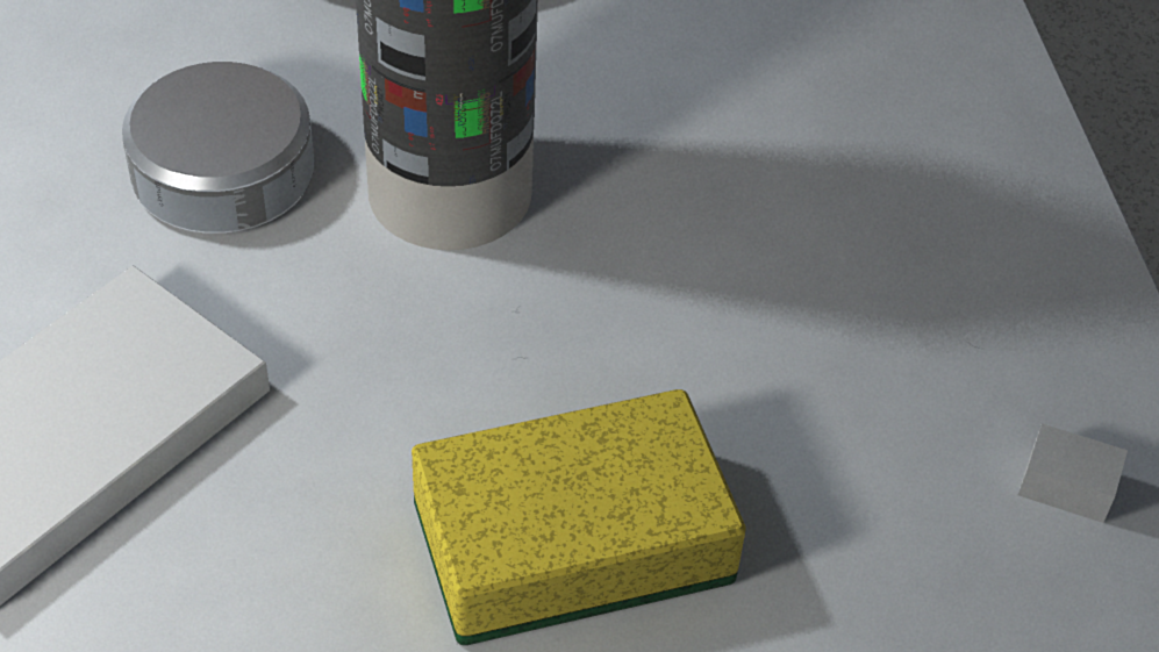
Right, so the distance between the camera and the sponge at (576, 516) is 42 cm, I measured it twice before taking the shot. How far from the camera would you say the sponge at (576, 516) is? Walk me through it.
Depth = 42.0 cm (your figure)
No estimate is needed, so the answer is 42.0 cm.
